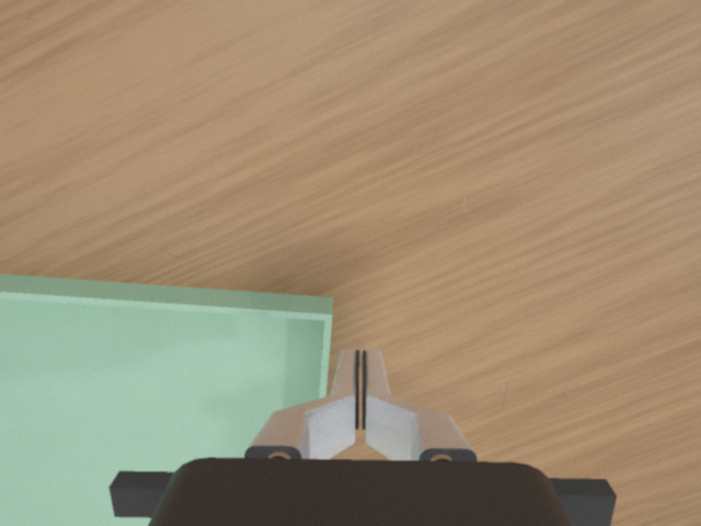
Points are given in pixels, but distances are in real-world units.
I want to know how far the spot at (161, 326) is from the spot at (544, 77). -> 179 mm
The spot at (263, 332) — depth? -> 210 mm
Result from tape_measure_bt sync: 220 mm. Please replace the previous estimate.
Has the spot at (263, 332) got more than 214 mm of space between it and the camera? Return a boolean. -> True
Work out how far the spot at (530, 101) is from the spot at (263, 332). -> 146 mm
